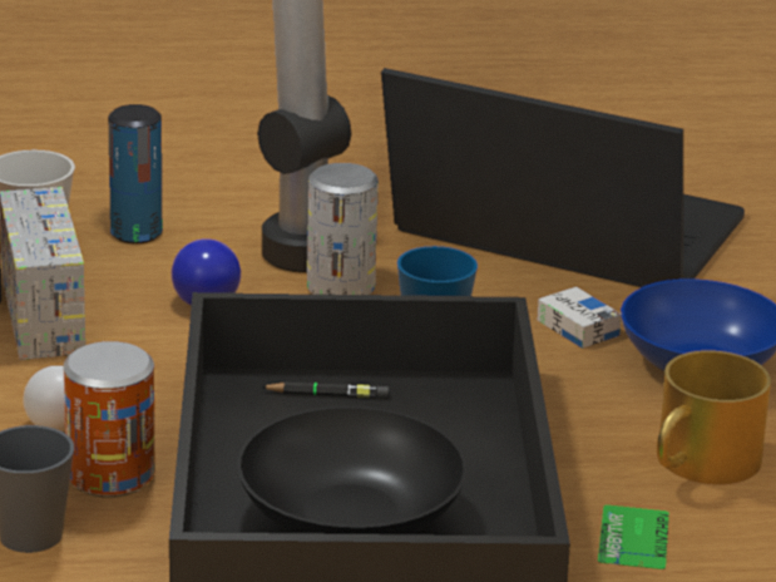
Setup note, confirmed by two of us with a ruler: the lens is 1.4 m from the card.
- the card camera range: 1.4 m.
